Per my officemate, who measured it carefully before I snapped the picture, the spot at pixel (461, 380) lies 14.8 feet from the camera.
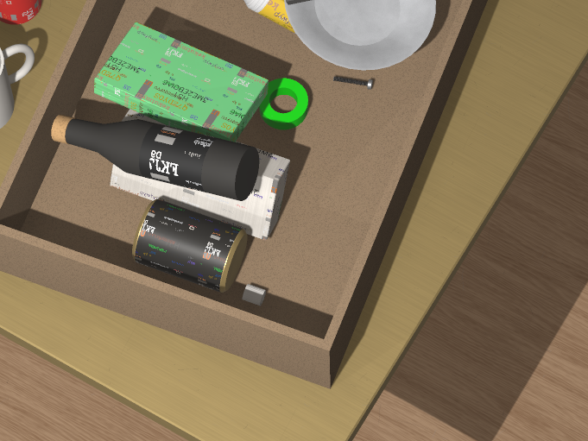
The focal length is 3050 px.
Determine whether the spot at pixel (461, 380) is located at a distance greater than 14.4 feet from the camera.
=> Yep.
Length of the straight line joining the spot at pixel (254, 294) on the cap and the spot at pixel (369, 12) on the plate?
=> Approximately 1.2 feet.
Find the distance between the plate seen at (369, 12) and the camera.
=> Approximately 12 feet.
